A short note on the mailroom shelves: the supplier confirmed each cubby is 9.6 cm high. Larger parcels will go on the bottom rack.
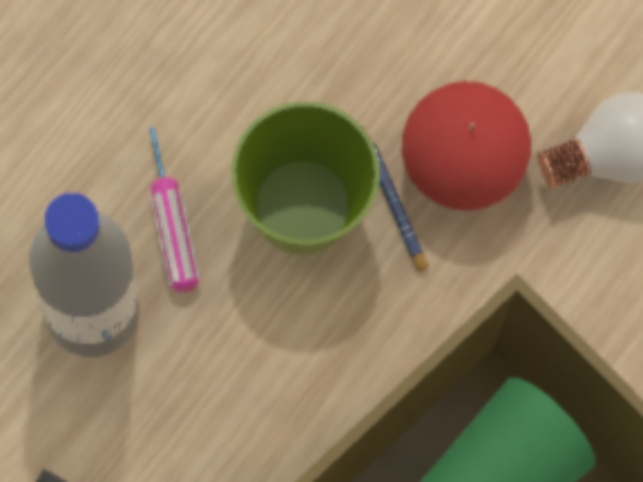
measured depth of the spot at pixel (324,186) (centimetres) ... 185
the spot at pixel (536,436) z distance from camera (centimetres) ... 165
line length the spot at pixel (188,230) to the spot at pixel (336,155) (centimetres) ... 10
